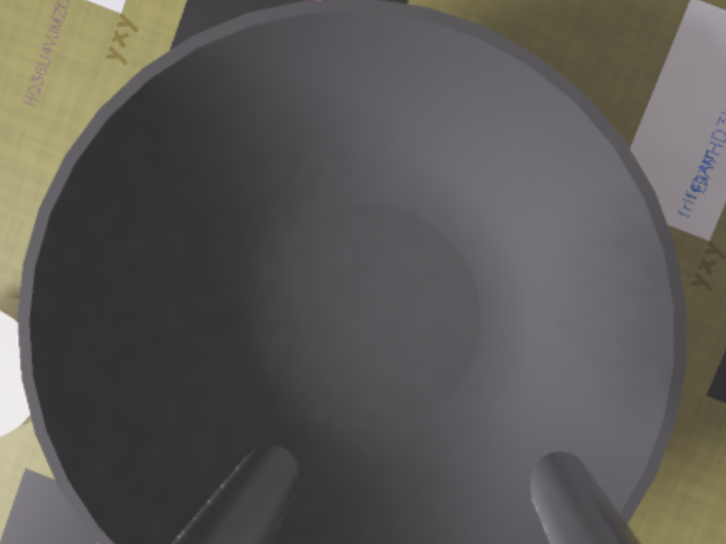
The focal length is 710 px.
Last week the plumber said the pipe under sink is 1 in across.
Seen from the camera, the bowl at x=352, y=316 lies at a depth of 8.3 in.
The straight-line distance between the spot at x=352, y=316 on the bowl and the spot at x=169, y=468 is 2.6 in.
